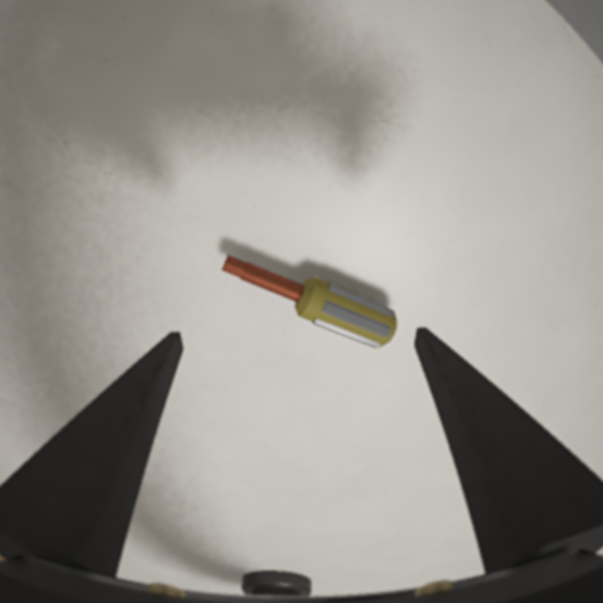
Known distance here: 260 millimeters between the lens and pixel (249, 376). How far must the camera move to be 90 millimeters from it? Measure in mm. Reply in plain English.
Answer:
It works out to 170 millimeters.
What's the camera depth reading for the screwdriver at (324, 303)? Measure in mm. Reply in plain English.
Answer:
203 millimeters.
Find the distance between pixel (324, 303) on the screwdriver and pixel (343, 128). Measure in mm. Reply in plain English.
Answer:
I get 90 millimeters.
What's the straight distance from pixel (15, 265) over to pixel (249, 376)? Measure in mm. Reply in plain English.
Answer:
I get 182 millimeters.
